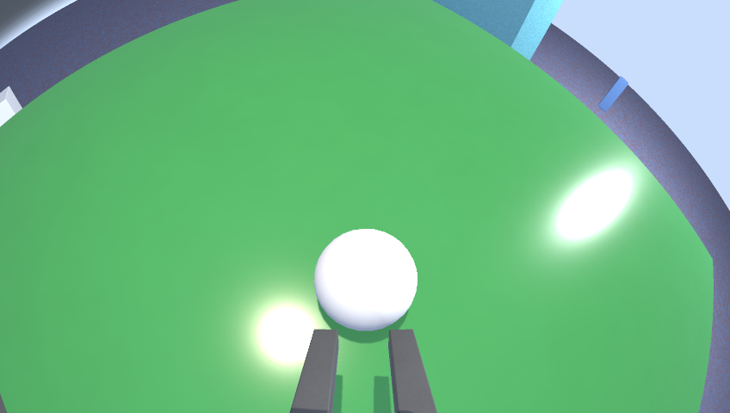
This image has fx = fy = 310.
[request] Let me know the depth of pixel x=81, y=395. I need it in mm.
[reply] around 132 mm
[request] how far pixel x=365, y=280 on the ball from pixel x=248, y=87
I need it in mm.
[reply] around 274 mm
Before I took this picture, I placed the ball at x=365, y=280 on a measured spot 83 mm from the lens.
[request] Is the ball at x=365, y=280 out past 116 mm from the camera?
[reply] no
